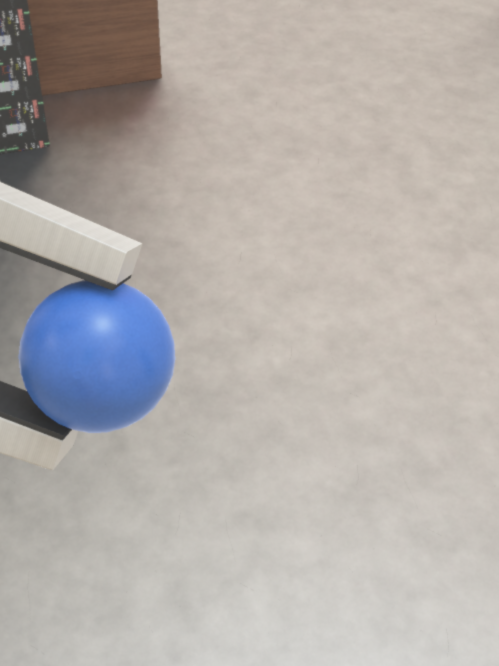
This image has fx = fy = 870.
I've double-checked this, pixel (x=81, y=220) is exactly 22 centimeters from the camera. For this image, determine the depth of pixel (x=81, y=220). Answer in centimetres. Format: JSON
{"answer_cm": 22}

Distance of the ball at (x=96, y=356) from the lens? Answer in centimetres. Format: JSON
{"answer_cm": 20.3}

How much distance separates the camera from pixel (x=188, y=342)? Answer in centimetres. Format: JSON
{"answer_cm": 145.5}

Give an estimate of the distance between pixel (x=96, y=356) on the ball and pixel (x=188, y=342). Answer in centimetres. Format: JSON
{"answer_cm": 125.4}

